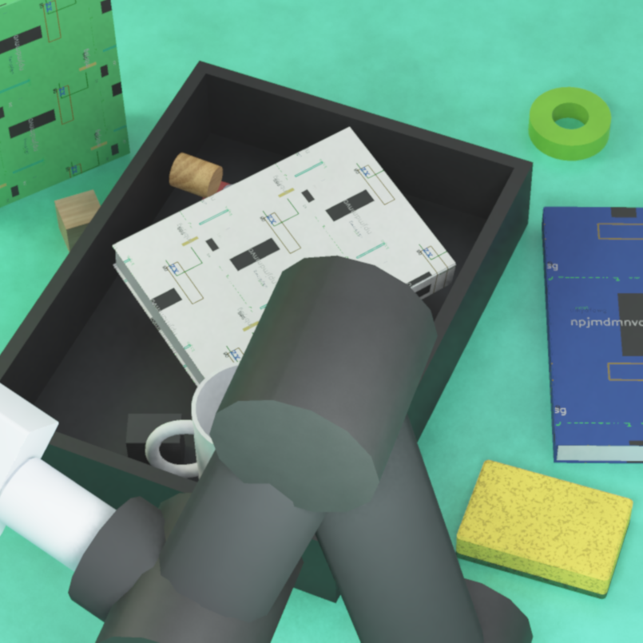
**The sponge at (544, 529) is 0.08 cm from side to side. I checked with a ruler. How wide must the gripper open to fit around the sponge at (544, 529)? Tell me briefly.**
That 0.08 cm doesn't fit this picture. I'd estimate 0.08 metres.

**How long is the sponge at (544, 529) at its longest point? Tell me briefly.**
0.12 metres end to end.

